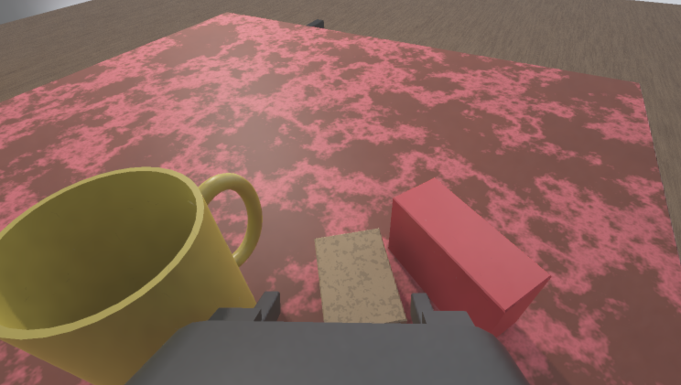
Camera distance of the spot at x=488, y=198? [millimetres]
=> It's about 286 mm away.
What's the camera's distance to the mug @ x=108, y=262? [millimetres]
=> The mug @ x=108, y=262 sits about 191 mm away.
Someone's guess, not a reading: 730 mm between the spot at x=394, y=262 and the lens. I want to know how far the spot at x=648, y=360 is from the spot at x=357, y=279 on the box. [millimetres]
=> They're about 183 mm apart.
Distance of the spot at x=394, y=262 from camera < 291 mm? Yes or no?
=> Yes
